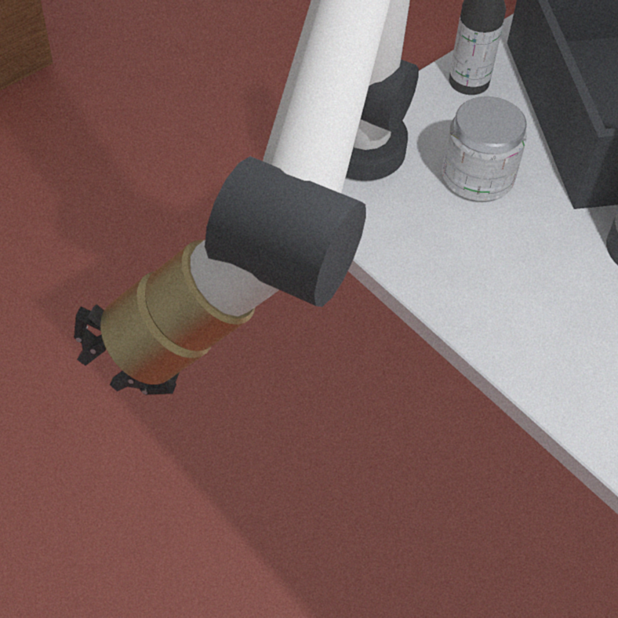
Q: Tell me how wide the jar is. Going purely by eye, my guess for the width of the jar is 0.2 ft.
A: Roughly 0.3 ft
